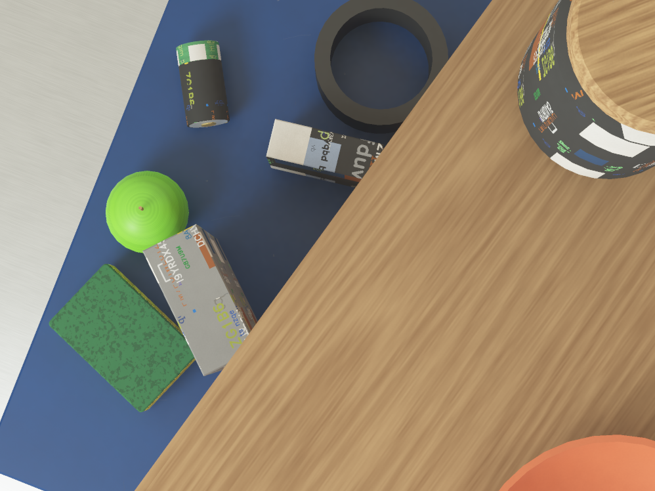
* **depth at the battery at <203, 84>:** 1.09 m
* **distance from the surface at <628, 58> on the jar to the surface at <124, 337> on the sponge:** 0.64 m
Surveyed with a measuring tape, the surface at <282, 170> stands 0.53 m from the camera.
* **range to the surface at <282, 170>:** 0.53 m
